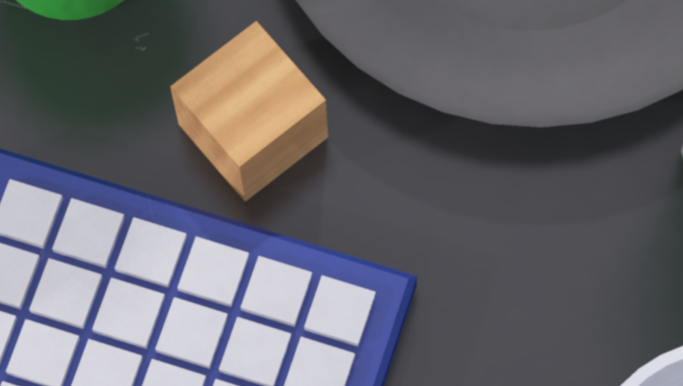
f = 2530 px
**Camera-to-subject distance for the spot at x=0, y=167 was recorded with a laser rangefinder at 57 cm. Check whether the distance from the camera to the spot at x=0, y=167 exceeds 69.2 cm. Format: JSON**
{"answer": false}

